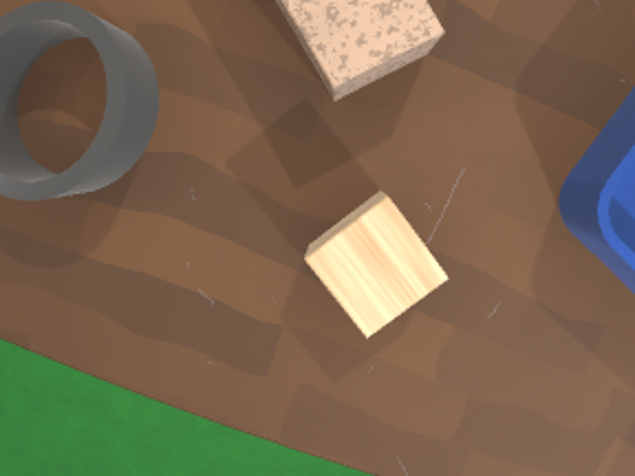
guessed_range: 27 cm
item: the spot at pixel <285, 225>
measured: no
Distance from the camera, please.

29.5 cm

